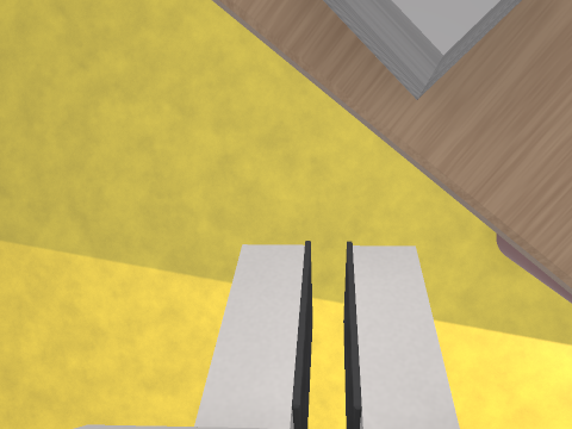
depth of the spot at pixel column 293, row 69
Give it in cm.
77.8 cm
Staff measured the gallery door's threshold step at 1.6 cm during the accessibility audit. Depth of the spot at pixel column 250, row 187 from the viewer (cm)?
82.4 cm
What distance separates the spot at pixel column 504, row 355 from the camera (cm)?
75.2 cm
